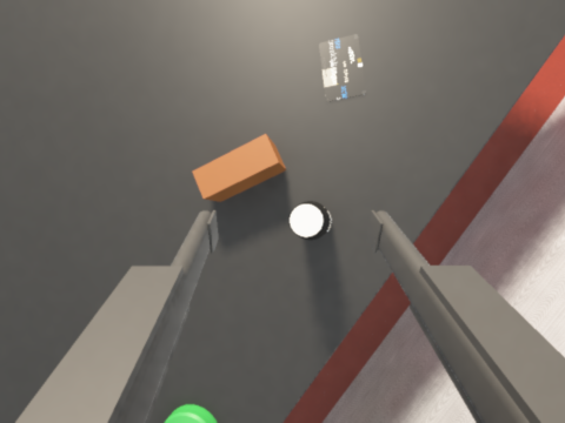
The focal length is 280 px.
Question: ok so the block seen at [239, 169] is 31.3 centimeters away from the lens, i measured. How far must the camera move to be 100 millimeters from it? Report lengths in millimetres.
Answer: 213

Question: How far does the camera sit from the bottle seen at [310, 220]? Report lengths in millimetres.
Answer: 229

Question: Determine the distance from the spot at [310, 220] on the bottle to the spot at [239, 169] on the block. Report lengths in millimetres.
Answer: 123

